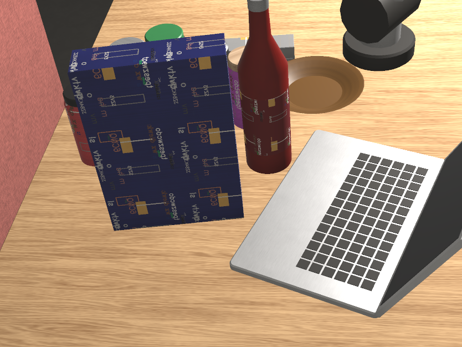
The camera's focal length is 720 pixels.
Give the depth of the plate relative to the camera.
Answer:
approx. 52.5 inches
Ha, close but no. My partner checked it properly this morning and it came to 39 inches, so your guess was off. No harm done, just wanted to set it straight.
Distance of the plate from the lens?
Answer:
39 inches
